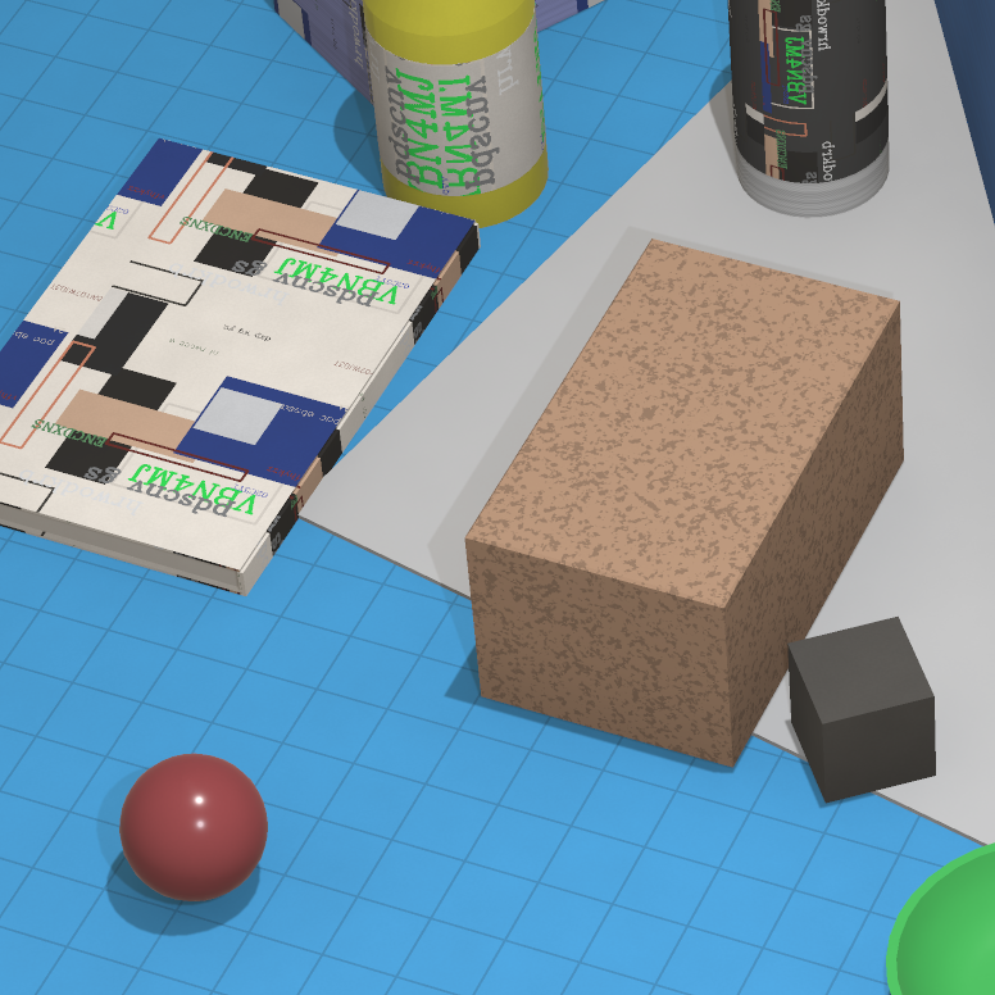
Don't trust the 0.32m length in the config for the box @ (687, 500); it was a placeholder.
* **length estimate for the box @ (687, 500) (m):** 0.16
